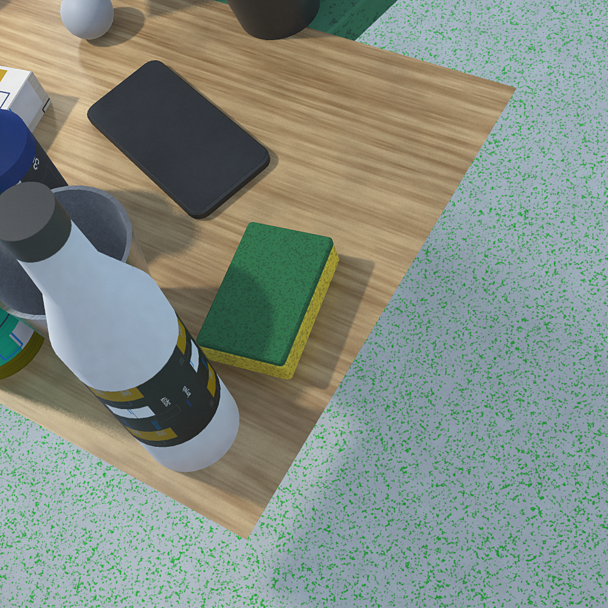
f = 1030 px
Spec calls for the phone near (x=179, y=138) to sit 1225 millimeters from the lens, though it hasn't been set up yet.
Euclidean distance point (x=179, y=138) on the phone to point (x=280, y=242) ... 138 millimeters
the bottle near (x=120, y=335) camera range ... 485 millimeters
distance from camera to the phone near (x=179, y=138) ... 732 millimeters
